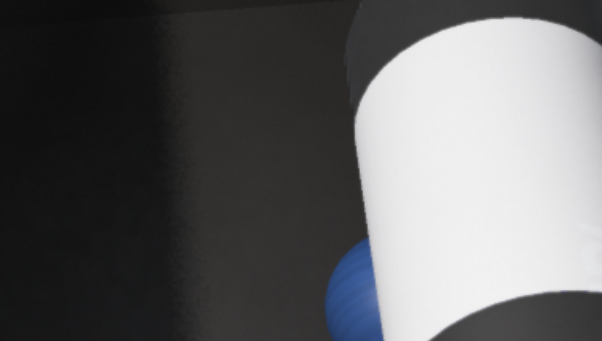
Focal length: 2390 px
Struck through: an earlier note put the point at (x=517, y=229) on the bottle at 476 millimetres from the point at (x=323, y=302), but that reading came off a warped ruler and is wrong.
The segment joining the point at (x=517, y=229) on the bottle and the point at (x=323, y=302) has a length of 188 millimetres.
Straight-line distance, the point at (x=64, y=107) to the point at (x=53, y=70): 14 millimetres.
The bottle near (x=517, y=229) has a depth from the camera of 455 millimetres.
